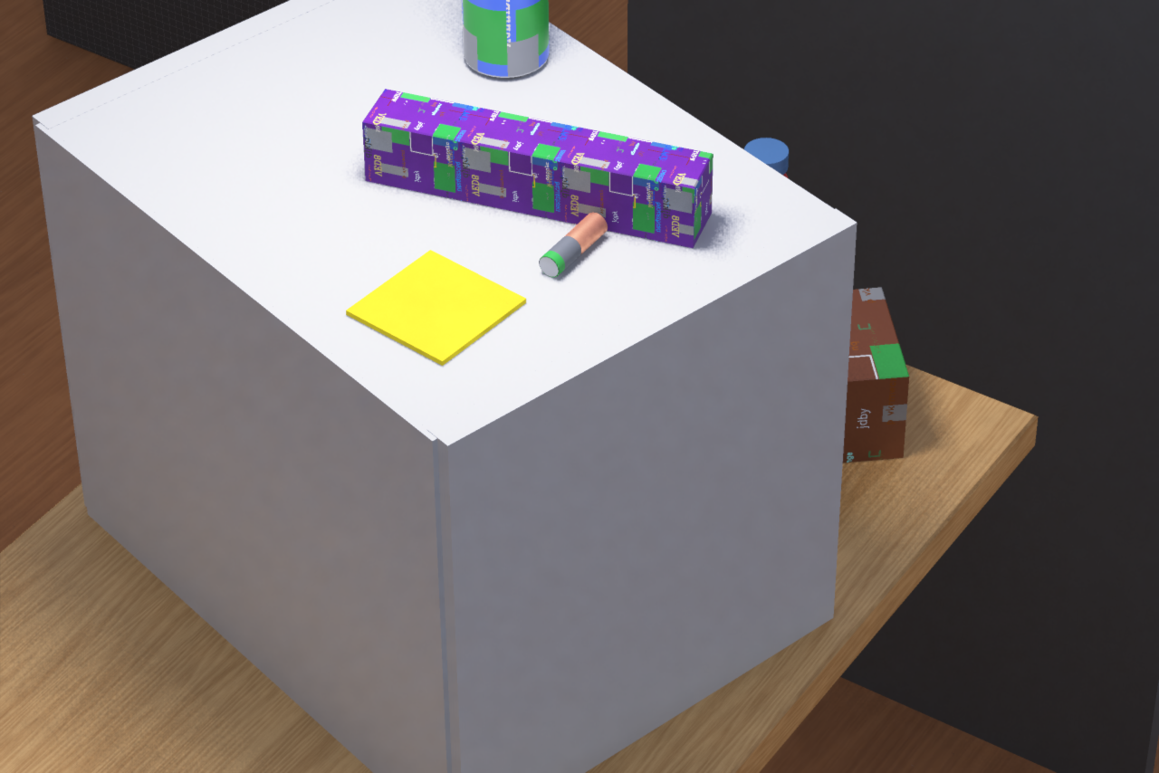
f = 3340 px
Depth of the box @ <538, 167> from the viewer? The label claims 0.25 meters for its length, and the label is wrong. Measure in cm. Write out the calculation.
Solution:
Actual size ~ 20.9 cm
Endpoints: (362, 132), (712, 202)
Apparent size = sqrt((712 - 362)**2 + (202 - 132)**2) = 357 px
Depth = focal length * actual size / apparent size = 3340 * 20.9 / 357 = 195.5 cm
